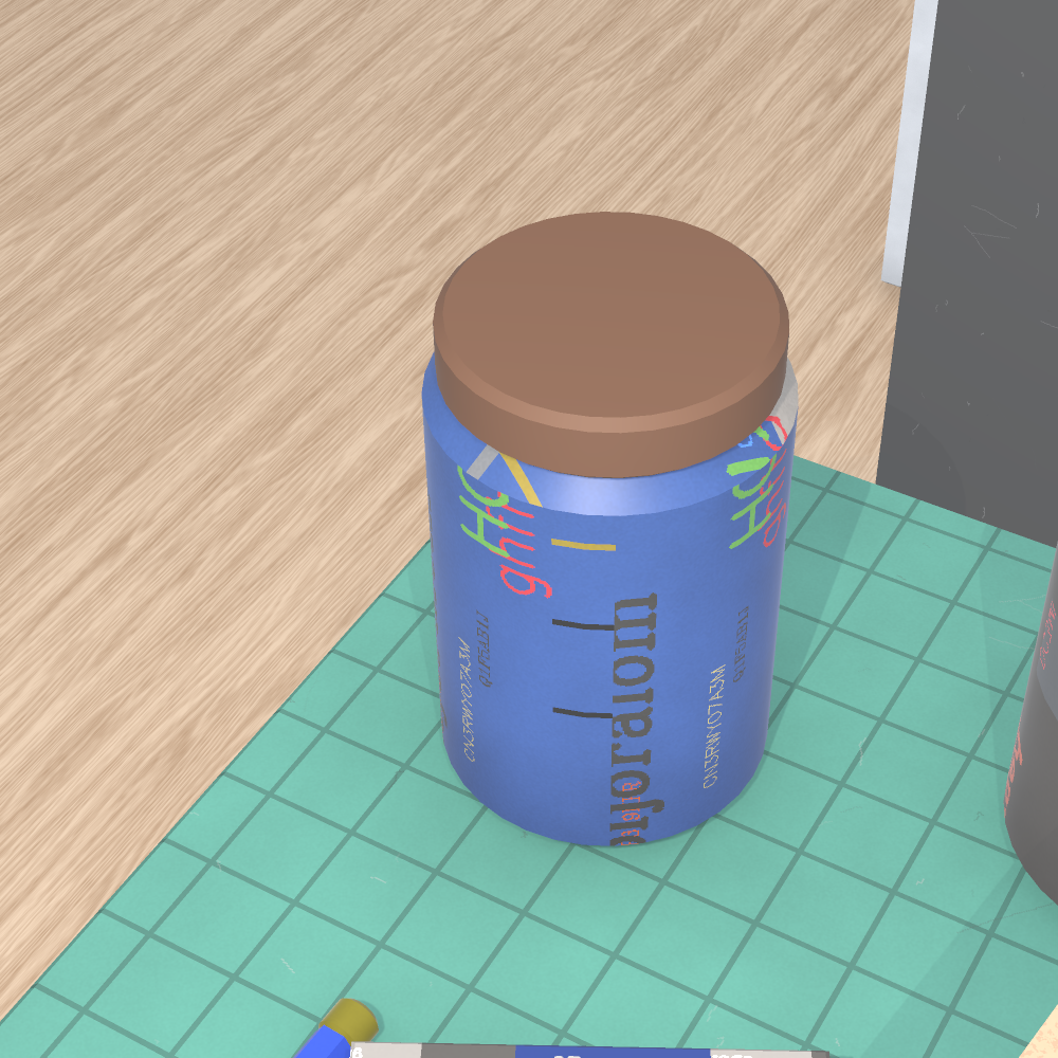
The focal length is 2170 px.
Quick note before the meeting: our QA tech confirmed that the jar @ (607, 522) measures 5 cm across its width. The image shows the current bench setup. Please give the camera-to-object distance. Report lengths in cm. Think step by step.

Actual size = 5.0 cm (from the question)
Opposite edges: (431, 539), (787, 518)
Size in the image = sqrt((787 - 431)^2 + (539 - 518)^2) = 357 px
Distance from the camera = focal length * actual size / size in the image = 2170 * 5.0 / 357 = 30.4 cm
